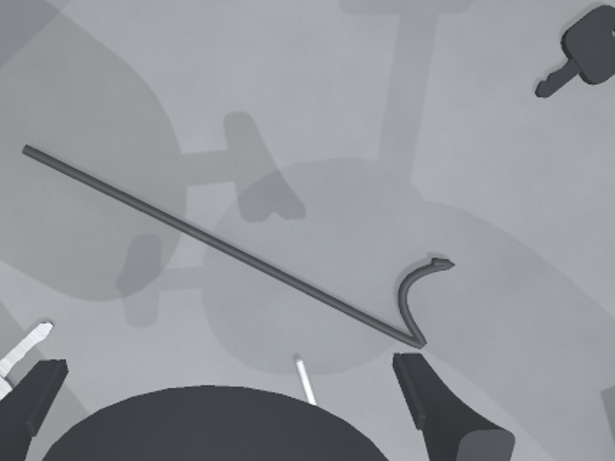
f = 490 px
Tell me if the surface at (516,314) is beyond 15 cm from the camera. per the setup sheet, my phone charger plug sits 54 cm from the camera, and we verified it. Yes
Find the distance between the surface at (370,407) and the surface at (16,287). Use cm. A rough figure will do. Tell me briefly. Around 16 cm.
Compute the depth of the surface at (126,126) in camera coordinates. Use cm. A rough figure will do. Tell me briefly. The depth is 19 cm.
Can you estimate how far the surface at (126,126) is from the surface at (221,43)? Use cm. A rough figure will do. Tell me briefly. Straight line: 5 cm.
